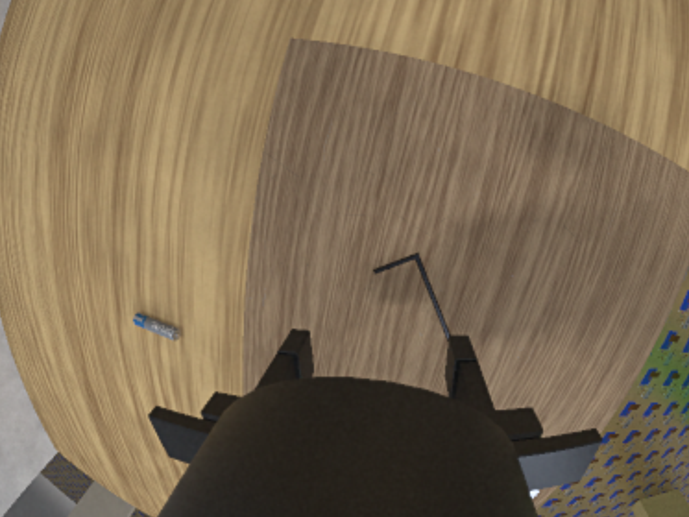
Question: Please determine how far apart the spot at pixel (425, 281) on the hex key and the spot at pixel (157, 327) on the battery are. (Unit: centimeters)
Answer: Looks like 20.4 centimetres.

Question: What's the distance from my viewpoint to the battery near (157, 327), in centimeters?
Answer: I'd say 22.9 centimetres.

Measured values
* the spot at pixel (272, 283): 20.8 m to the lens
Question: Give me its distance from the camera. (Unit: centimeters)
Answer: It looks closer to 20.8 centimetres, so I'd double-check that 20.8 m.

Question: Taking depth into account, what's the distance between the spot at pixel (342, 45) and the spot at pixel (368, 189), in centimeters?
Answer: Somewhere around 8.5 centimetres.

